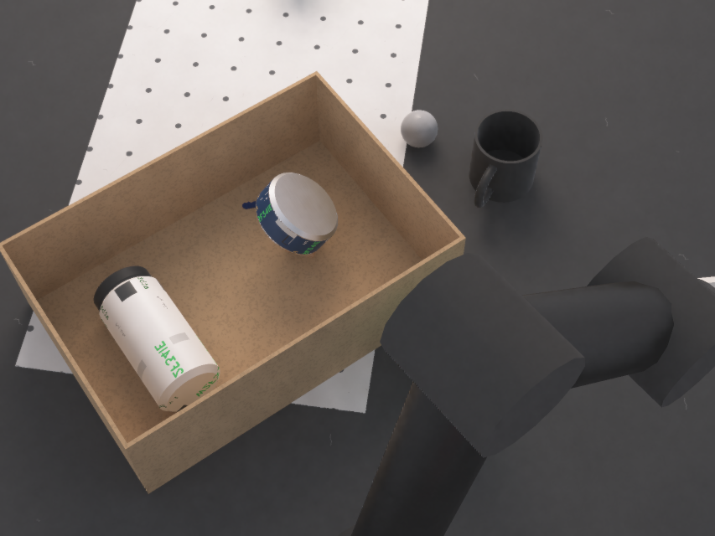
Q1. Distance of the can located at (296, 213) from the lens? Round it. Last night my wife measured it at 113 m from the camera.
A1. About 113 cm, going by the photo. Is 113 m a typo?

